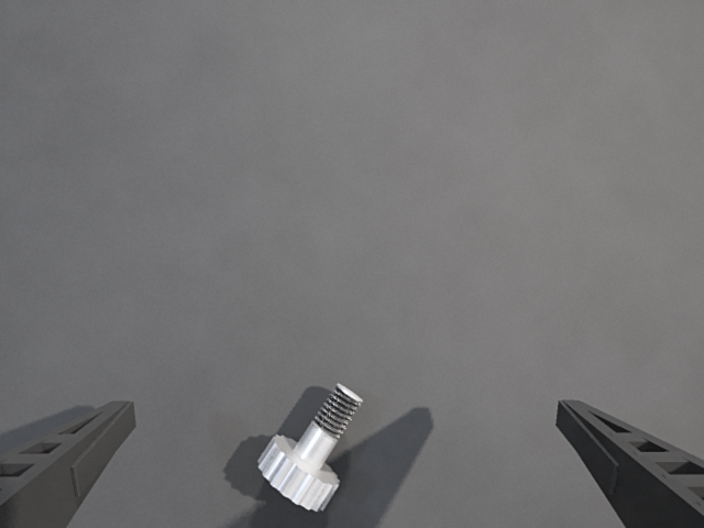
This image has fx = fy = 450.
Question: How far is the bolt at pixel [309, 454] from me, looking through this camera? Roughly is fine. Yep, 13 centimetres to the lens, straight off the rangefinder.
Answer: 13 centimetres

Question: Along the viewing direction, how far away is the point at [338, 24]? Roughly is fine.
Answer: roughly 16 centimetres

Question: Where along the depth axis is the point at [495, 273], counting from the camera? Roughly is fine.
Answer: roughly 16 centimetres

